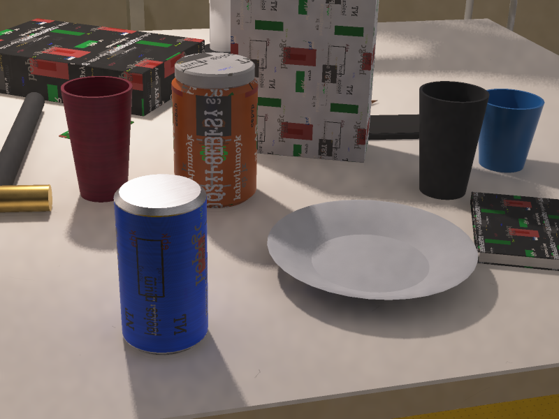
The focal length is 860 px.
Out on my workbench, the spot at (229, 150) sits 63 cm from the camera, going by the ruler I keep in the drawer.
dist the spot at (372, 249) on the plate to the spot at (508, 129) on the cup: 19.2 cm.
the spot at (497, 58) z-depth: 104.8 cm.
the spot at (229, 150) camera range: 63 cm.
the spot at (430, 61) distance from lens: 102.7 cm.
